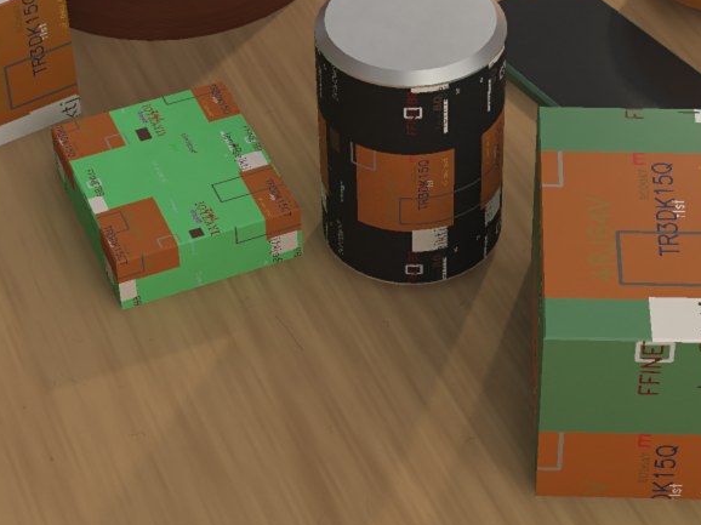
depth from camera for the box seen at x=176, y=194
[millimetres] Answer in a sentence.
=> The box seen at x=176, y=194 sits about 823 millimetres away.
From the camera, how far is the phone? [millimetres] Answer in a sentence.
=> Its depth is about 918 millimetres.
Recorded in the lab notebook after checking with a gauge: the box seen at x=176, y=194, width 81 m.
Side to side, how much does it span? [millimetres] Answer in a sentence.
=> About 81 millimetres, going by the photo. Is 81 m a typo?
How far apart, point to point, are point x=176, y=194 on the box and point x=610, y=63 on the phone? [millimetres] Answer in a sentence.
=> I'd say 216 millimetres.
